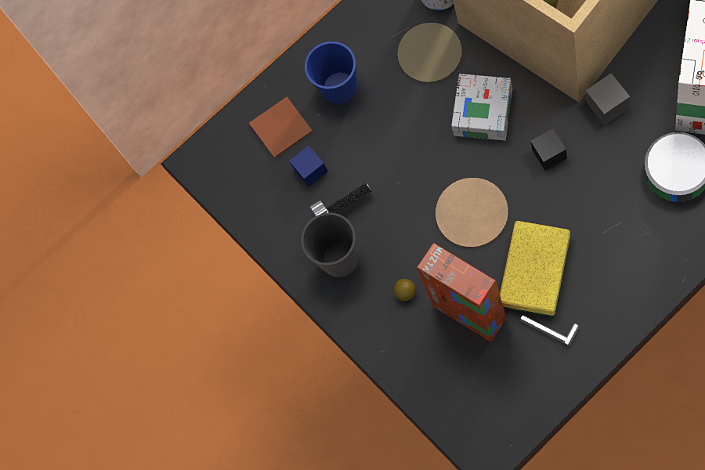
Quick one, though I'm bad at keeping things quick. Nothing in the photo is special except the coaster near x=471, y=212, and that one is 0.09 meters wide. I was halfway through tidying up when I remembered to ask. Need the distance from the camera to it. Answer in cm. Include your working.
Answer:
Actual size ≈ 9.0 cm, as given
Edges: (435, 212), (507, 212)
Size in the image = 507 - 435 = 72 px
Focal length ≈ 1650 px
Distance = focal length * actual size / size in the image = 1650 * 9.0 / 72 = 206.2 cm
